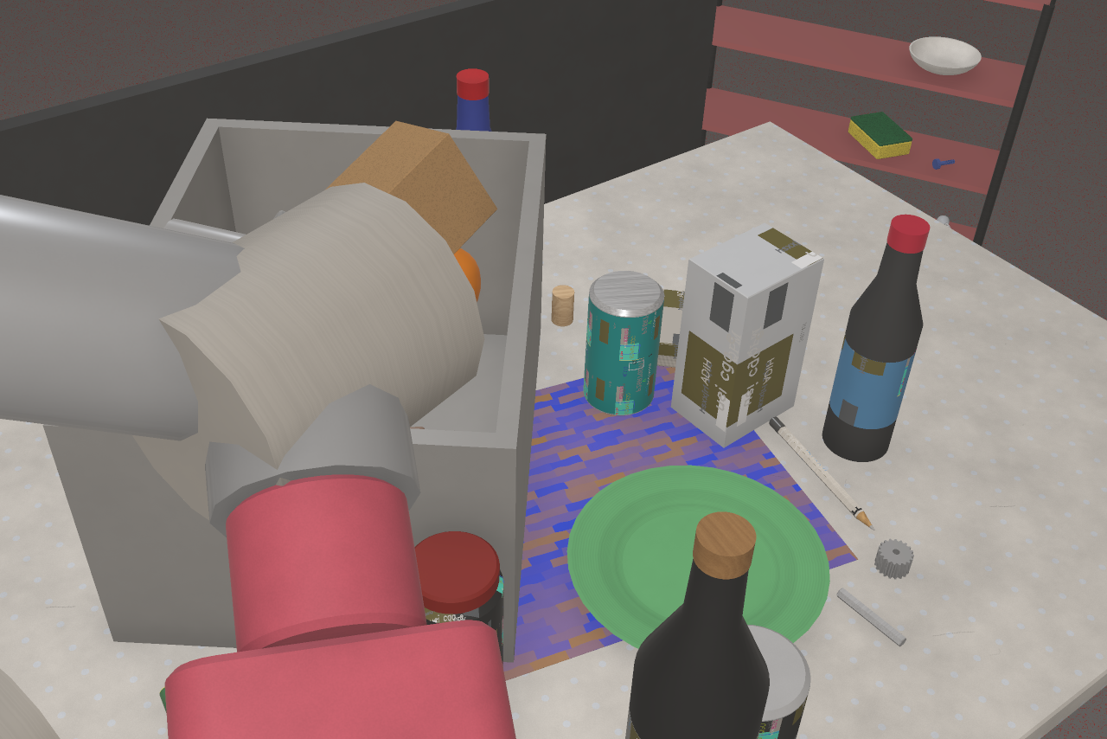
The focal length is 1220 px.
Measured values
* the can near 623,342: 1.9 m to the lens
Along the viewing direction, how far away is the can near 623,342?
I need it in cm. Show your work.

Depth = 190.0 cm (from the question)
Answer: 190.0 cm
